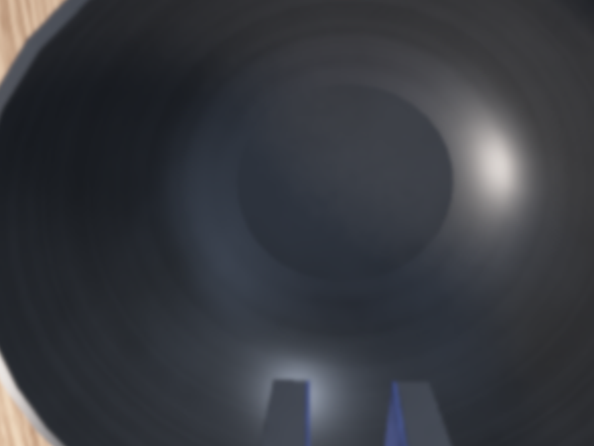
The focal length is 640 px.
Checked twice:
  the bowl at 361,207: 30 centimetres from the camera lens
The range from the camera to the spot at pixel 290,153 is 28.9 centimetres.
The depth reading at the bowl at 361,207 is 30 centimetres.
